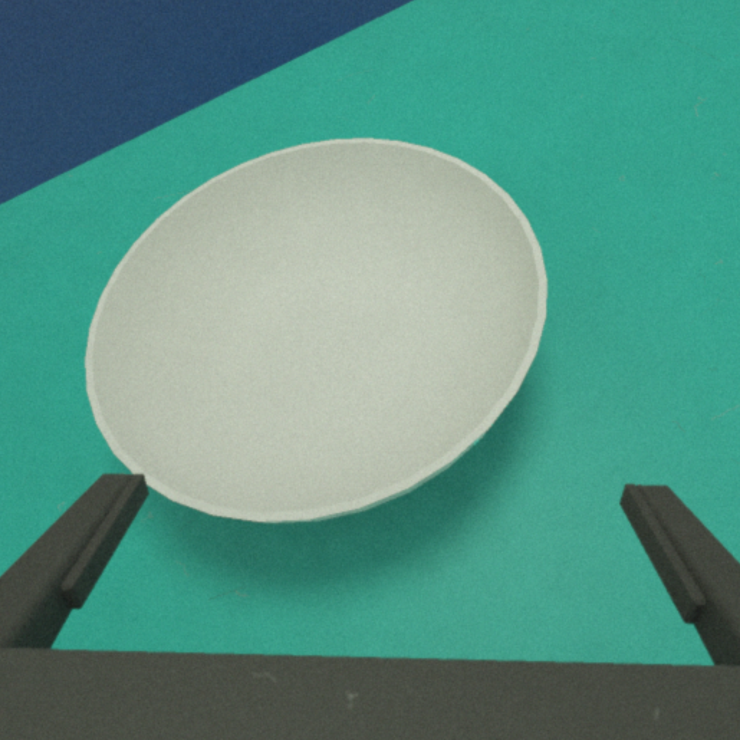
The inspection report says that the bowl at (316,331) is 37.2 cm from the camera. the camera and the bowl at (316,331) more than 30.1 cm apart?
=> Yes.
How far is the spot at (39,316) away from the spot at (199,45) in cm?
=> Around 327.9 cm.
